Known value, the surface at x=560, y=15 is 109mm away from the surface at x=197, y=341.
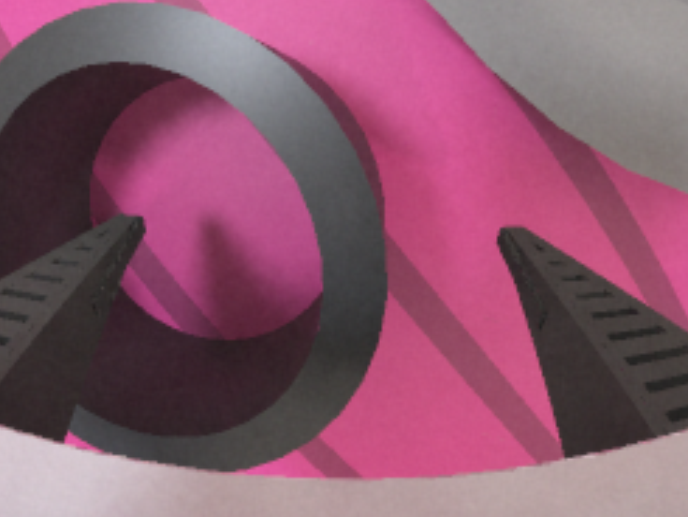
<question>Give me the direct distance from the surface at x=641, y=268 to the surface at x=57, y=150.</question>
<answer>about 137mm</answer>
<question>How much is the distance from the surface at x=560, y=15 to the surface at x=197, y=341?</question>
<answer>109mm</answer>
